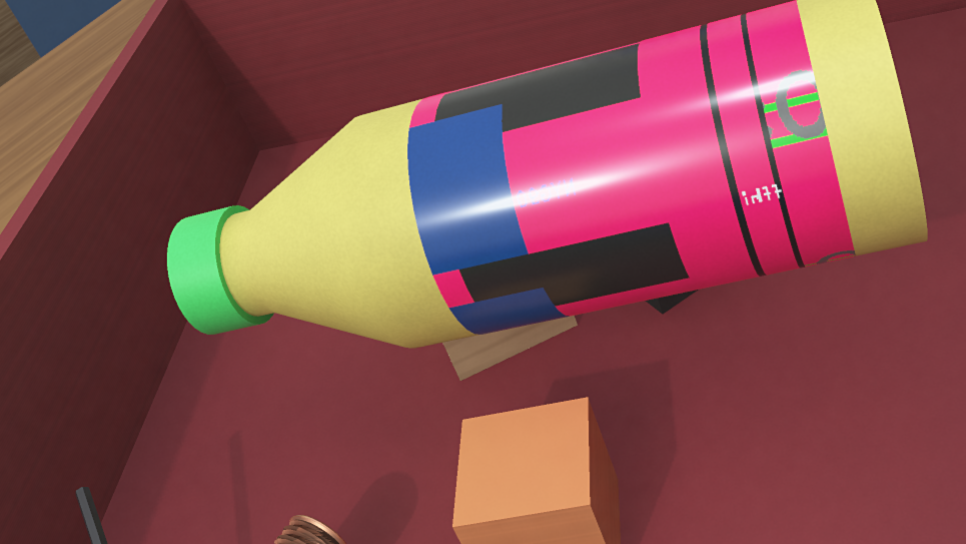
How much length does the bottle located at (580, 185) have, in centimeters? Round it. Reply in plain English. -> The longest visible dimension of the bottle located at (580, 185) is 17 cm.
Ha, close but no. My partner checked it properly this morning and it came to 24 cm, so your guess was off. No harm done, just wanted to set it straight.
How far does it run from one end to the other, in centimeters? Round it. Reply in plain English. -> The longest visible dimension of the bottle located at (580, 185) is 24 cm.
